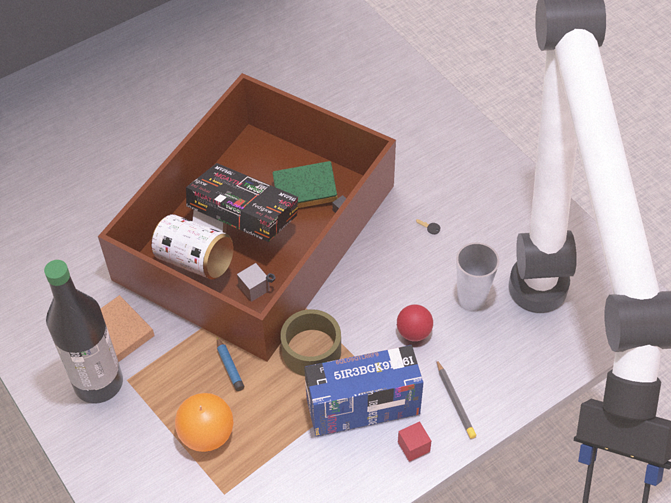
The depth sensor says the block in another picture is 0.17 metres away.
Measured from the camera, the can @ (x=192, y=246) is 1.71 metres away.
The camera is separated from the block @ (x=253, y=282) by 1.77 metres.
